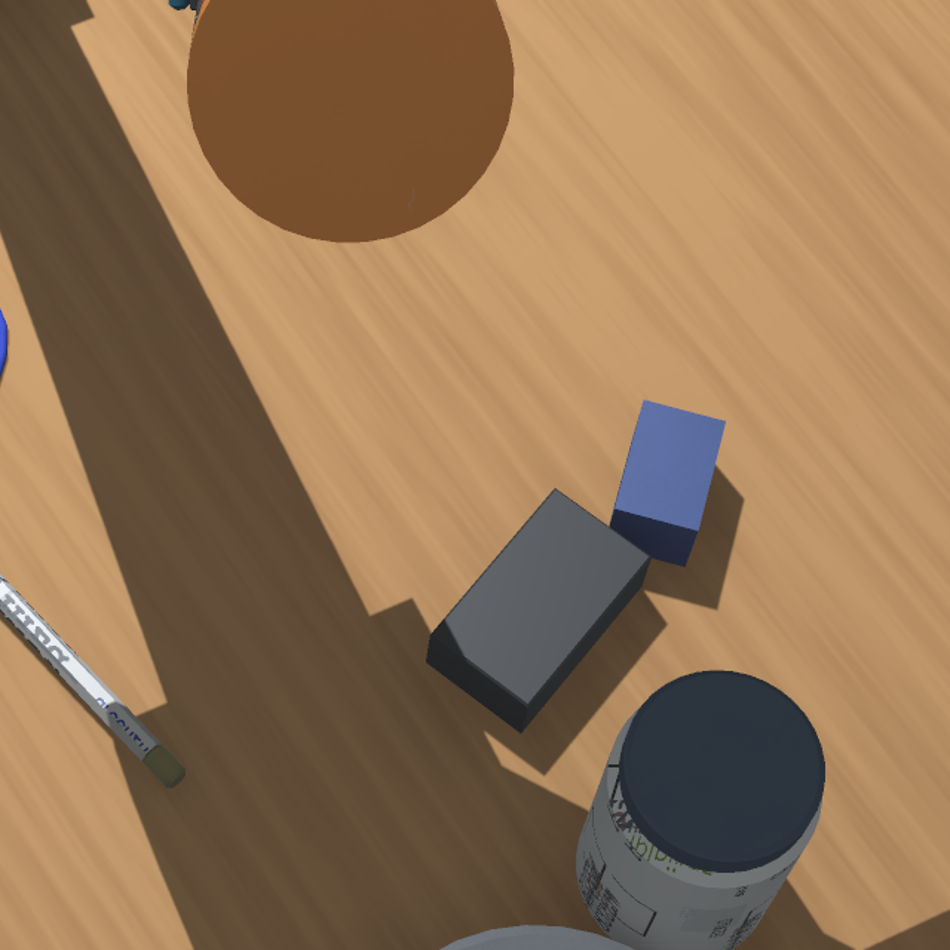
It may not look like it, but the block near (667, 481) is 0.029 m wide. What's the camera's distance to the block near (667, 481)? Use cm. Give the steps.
Physical span = 2.9 cm (as stated)
Endpoints: (624, 472), (707, 494)
Span in pixels = √((707 − 624)² + (494 − 472)²) = 86 px
Focal length ≈ 2750 px
Distance = focal length × physical span ÷ span in pixels = 2750 × 2.9 ÷ 86 = 92.7 cm
